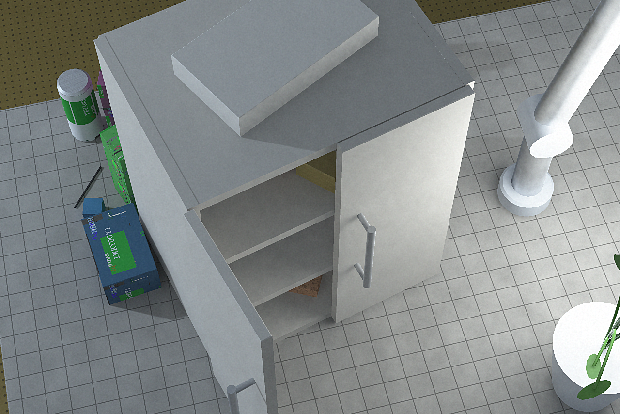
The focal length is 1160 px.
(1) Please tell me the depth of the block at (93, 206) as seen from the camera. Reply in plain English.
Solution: Roughly 180 cm.
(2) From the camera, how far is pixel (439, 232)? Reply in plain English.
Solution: It's roughly 164 cm from the lens.
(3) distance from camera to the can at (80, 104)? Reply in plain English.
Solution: It's 180 cm away.
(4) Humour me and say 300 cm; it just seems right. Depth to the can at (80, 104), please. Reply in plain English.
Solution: 180 cm or so.
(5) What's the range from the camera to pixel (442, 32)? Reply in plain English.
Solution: I'd say 201 cm.
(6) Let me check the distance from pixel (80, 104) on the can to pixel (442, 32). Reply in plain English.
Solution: The distance is about 64 cm.
